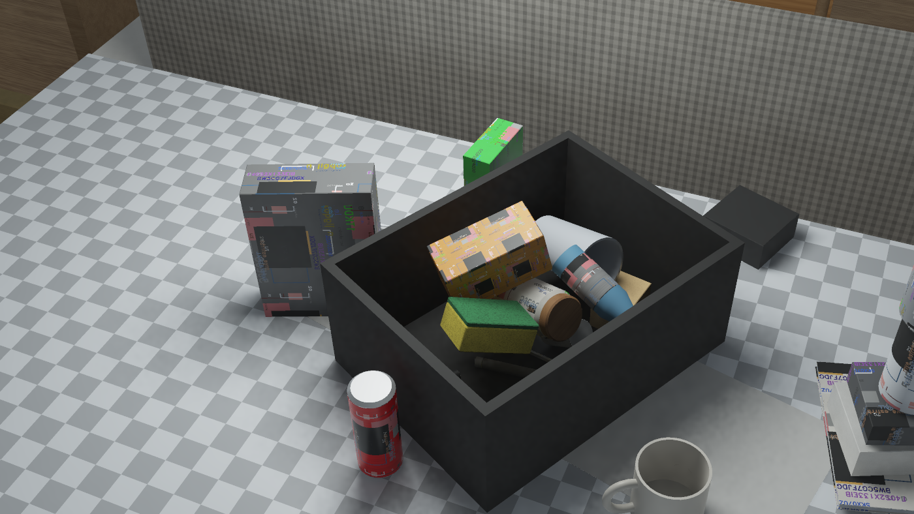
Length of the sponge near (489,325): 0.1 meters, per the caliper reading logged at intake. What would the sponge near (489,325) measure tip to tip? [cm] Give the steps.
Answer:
Physical size = 10.0 cm (from the question)
There's nothing to calculate: the length is 10.0 cm.
